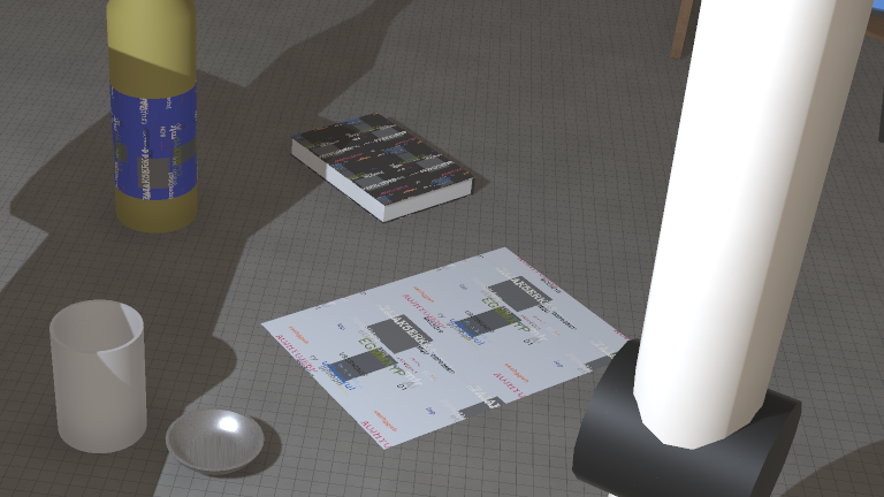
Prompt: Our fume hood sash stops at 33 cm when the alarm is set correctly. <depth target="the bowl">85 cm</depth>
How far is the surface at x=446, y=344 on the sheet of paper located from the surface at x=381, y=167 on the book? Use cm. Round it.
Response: 23 cm

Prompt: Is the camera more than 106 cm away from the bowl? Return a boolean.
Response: False

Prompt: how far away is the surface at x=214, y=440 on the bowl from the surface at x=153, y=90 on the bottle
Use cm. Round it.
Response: 29 cm

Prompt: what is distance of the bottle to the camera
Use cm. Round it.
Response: 99 cm

